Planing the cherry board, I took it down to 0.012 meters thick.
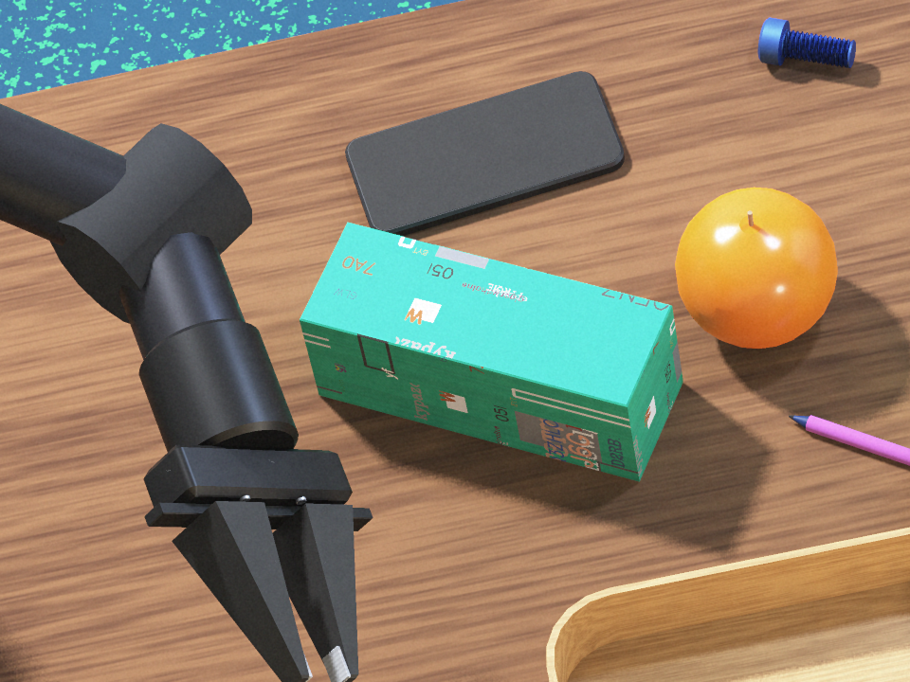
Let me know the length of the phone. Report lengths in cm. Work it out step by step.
Distance from the camera ≈ 248.3 cm
Edge pixels: (358, 193), (610, 116)
Span in the image = sqrt((610 - 358)^2 + (193 - 116)^2) = 264 px
Focal length ≈ 4620 px
True span = distance from the camera * span in the image / focal length = 248.3 * 264 / 4620 = 14.2 cm
